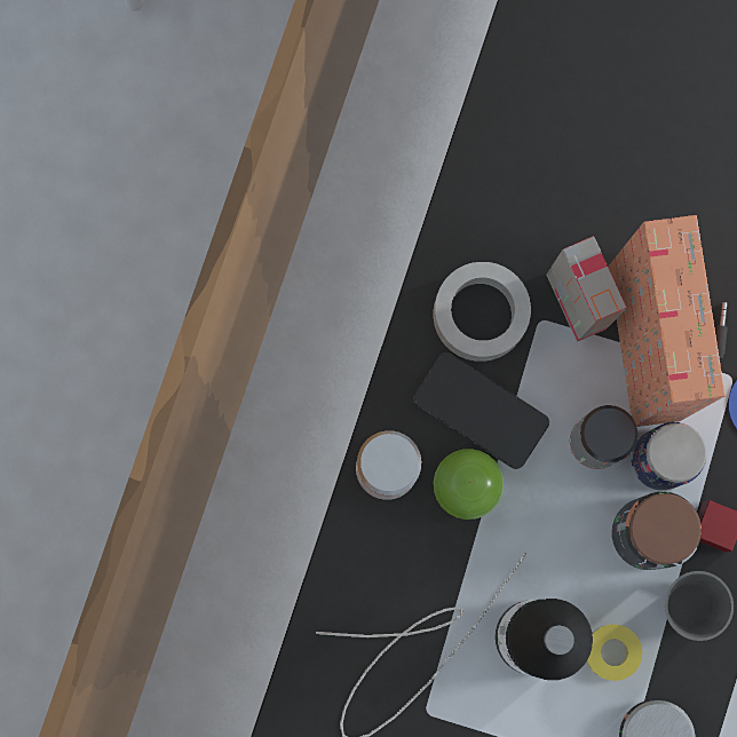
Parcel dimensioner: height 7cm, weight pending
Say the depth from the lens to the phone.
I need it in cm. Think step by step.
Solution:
Actual span: about 7.4 cm
Edge pixels: (464, 436), (497, 385)
Span in the image = sqrt((497 - 464)^2 + (436 - 385)^2) = 61 px
Focal length: about 2190 px
Distance from the camera = focal length * actual span / span in the image = 2190 * 7.4 / 61 = 265.7 cm
